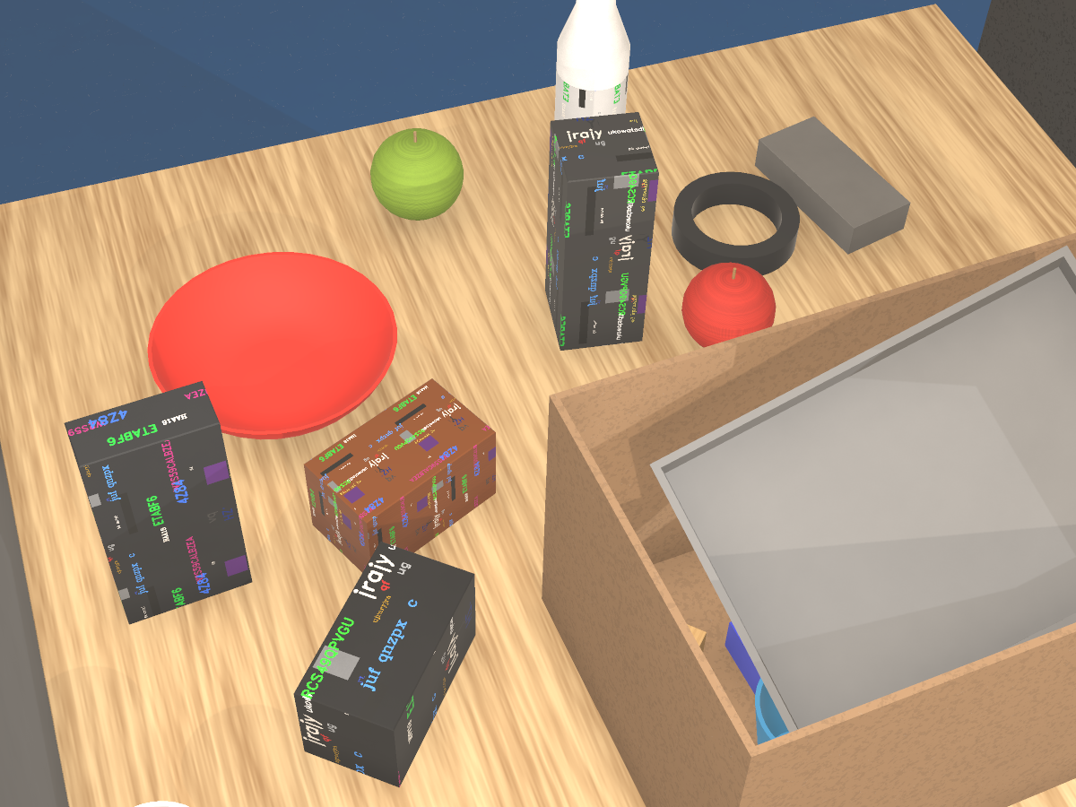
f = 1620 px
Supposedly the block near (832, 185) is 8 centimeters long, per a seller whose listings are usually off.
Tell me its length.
14 centimeters
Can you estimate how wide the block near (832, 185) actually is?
7 centimeters
